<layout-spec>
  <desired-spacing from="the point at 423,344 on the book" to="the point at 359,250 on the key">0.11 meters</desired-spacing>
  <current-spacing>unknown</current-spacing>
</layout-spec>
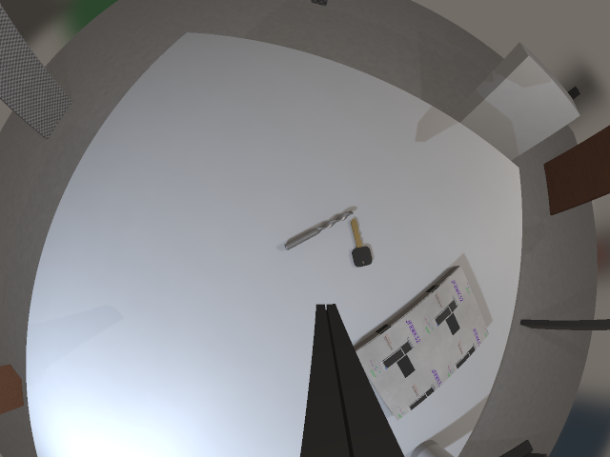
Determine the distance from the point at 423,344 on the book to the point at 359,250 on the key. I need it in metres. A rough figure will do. 0.14
